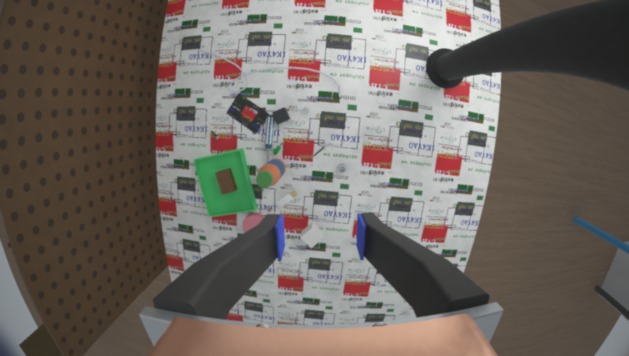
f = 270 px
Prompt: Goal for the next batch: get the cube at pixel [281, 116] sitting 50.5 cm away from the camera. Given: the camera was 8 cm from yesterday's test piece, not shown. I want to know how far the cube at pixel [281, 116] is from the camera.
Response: 52.8 cm

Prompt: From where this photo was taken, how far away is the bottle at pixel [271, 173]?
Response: 47.7 cm

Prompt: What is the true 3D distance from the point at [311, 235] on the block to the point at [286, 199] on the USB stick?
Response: 9.8 cm

